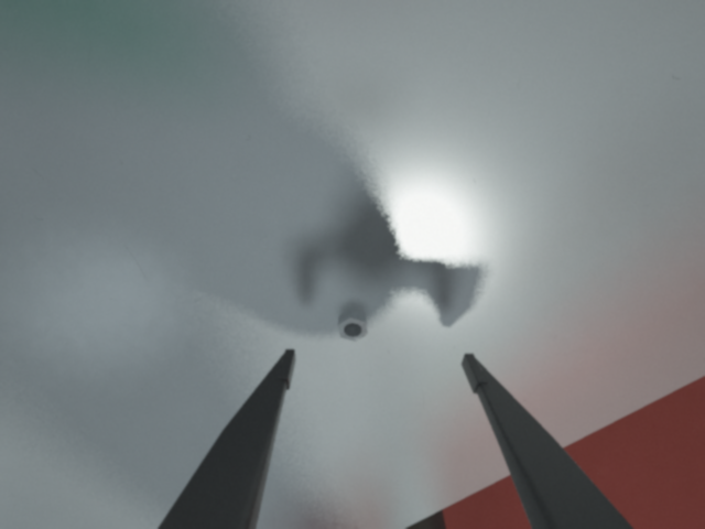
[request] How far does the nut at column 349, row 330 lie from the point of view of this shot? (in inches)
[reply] Around 6.4 inches
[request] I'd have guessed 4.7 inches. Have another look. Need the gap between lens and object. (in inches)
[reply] Around 6.4 inches
